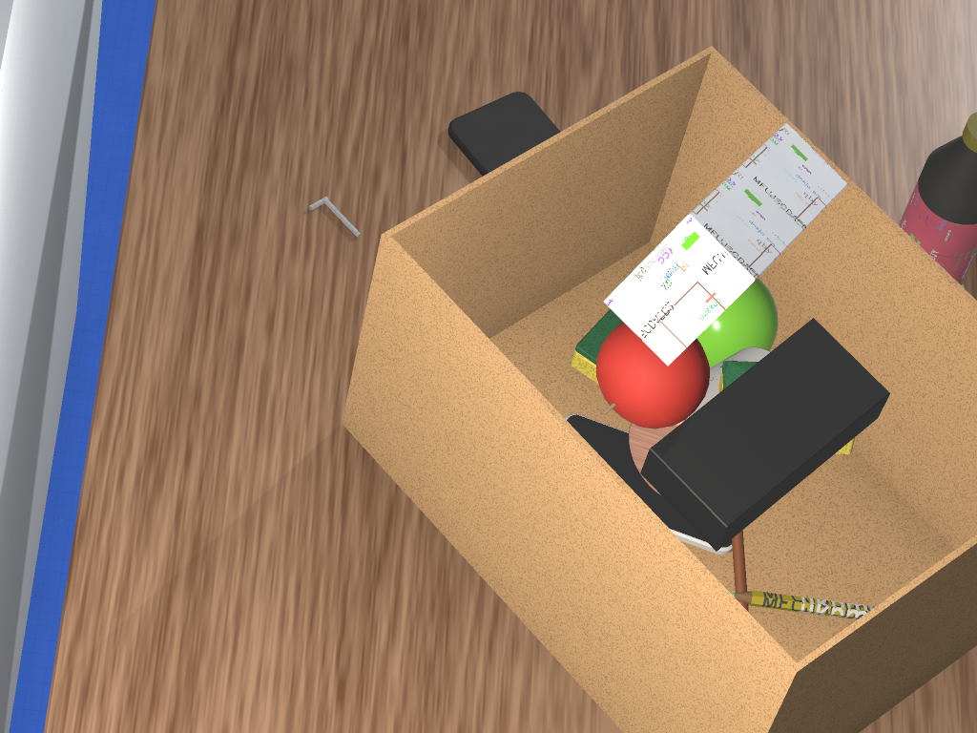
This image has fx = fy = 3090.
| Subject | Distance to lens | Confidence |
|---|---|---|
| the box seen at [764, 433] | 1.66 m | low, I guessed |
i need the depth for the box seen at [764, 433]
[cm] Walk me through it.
True span ~ 15.7 cm
Endpoints: (674, 507), (854, 358)
Span in the image = sqrt((854 - 674)**2 + (507 - 358)**2) = 234 px
Distance from the camera = focal length * true span / span in the image = 3090 * 15.7 / 234 = 207.3 cm
